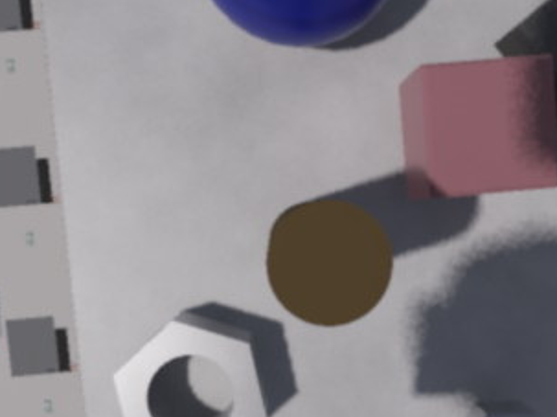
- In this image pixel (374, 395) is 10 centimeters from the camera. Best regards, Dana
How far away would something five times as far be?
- 50 centimeters
